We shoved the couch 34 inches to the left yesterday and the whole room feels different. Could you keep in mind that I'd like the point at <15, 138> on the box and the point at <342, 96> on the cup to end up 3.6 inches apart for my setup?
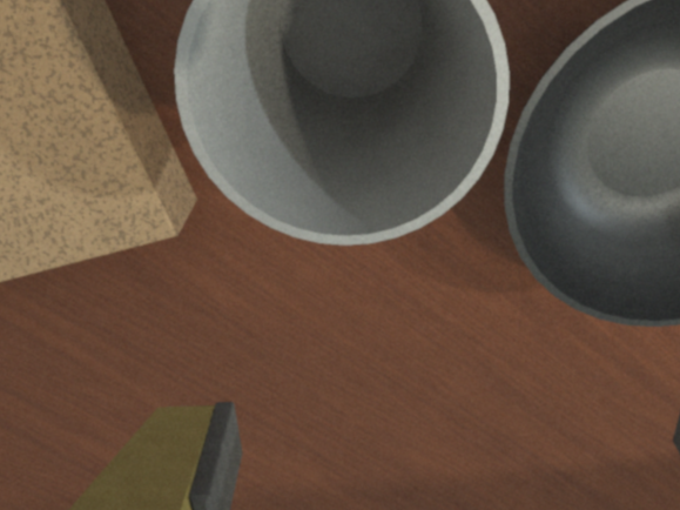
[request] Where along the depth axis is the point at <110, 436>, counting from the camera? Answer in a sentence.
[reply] It's about 14 inches away.
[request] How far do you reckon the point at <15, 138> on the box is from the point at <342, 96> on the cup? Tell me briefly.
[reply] About 4.6 inches.
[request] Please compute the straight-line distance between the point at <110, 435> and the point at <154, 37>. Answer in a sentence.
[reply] My estimate is 8.4 inches.
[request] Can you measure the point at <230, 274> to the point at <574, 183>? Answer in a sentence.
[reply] The distance is about 6.1 inches.
